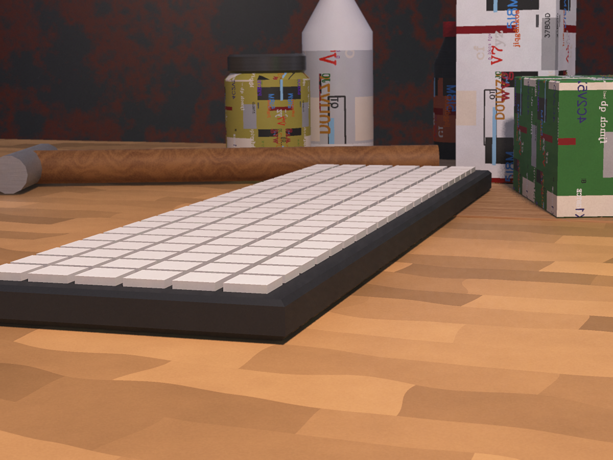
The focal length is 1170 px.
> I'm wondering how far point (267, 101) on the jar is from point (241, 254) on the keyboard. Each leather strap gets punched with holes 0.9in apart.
18.7in
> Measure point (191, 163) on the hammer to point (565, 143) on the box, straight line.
12in
